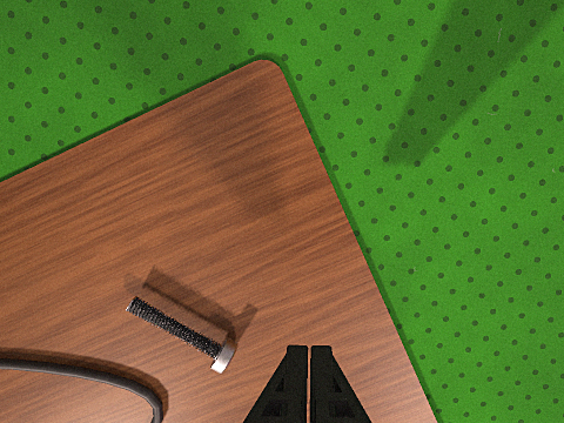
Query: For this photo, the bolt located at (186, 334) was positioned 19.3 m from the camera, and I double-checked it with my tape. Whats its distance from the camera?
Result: I think there's been a mix-up: it looks like 19.3 centimetres, not 19.3 m.
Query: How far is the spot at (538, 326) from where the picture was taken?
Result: 19.2 centimetres.
